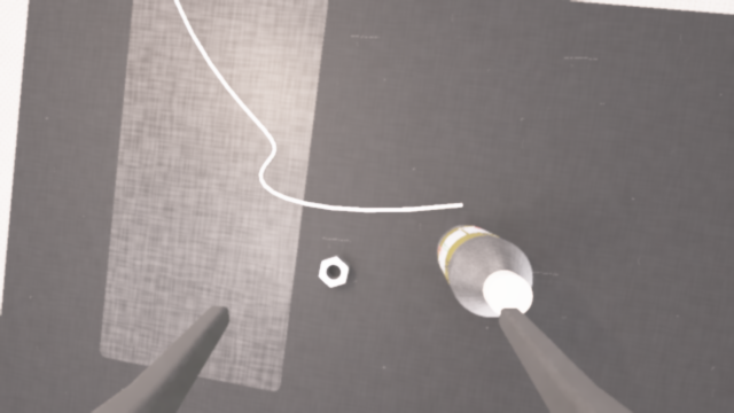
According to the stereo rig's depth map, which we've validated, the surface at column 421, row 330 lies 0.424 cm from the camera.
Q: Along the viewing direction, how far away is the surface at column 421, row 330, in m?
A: It looks closer to 0.424 metres, so I'd double-check that 0.424 cm.
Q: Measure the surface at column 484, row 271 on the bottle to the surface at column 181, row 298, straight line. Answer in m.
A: About 0.396 metres.
